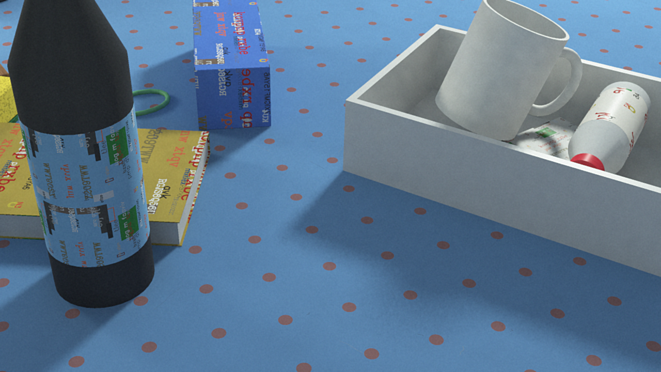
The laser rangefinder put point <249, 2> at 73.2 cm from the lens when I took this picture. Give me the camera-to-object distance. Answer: 73.2 cm
